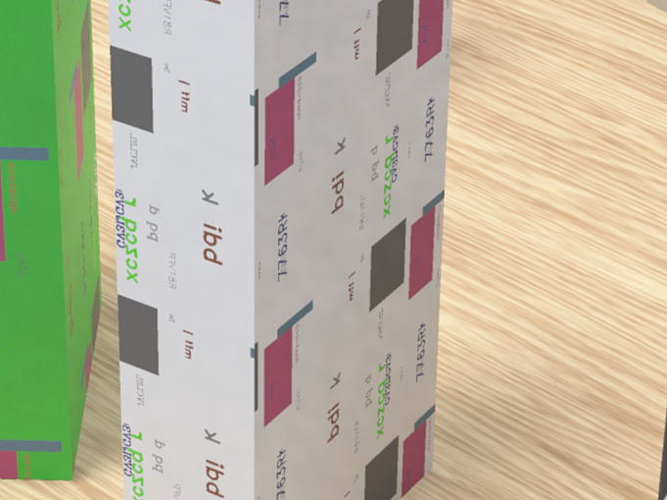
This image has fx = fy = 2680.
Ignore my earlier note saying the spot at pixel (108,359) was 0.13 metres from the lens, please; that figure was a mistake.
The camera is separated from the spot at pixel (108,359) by 0.783 metres.
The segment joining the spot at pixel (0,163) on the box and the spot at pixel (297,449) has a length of 0.105 metres.
